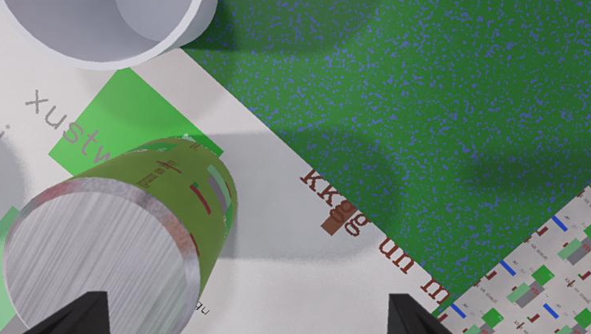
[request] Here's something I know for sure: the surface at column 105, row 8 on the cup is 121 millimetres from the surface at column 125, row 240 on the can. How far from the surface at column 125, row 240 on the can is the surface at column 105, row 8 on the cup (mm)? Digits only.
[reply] 121
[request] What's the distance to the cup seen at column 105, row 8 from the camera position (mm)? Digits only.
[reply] 212
